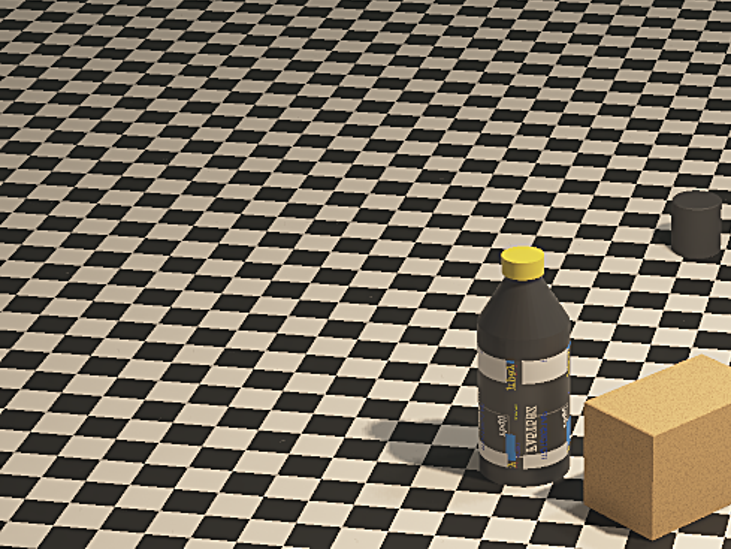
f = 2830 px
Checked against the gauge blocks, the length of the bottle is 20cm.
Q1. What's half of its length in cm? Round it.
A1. 10cm

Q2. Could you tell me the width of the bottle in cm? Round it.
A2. 7cm

